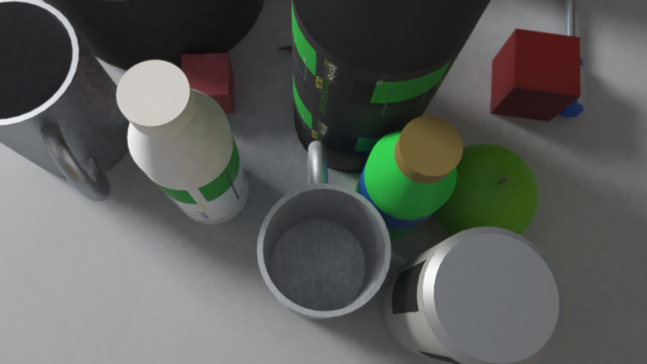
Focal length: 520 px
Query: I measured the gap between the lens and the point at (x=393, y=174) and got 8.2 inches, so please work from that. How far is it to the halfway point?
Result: 4.1 inches
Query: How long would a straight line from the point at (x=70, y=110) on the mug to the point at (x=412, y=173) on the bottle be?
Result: ~6 inches
